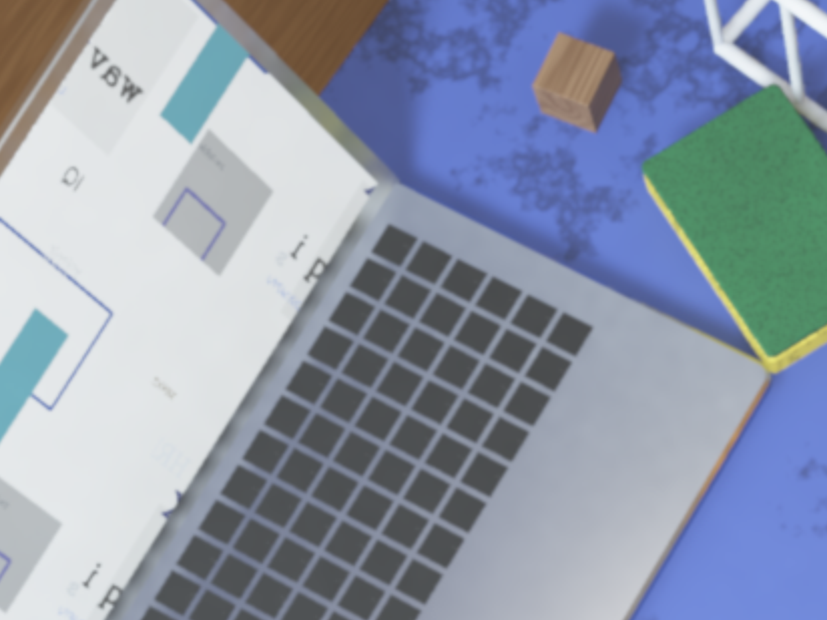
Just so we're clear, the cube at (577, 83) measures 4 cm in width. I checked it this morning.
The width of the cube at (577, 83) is 4 cm.
